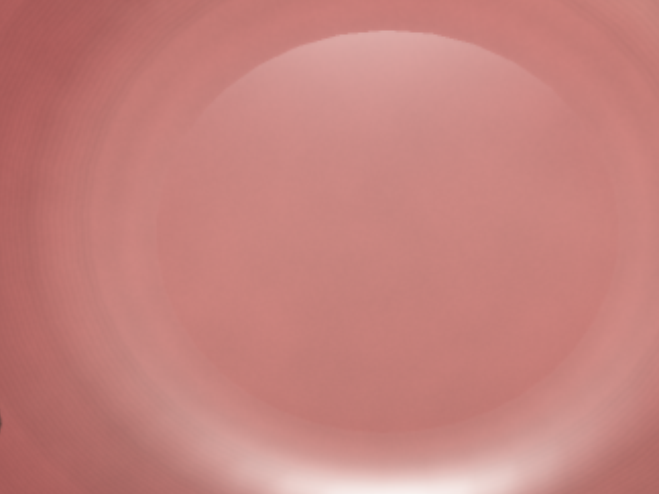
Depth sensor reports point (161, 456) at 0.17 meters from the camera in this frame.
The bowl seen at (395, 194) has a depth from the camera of 0.15 meters.
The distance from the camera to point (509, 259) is 0.15 meters.
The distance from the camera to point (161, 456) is 0.17 meters.
